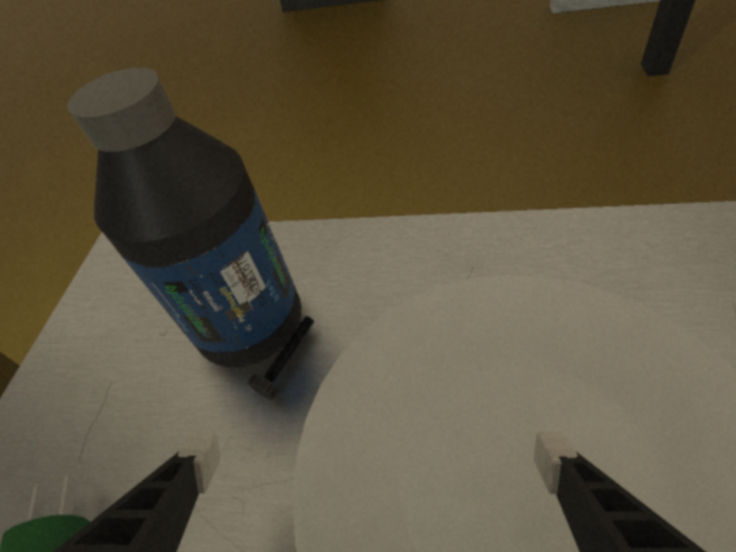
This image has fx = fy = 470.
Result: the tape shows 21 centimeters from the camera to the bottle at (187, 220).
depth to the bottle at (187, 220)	21 centimeters
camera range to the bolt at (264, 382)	27 centimeters
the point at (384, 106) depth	257.2 centimeters
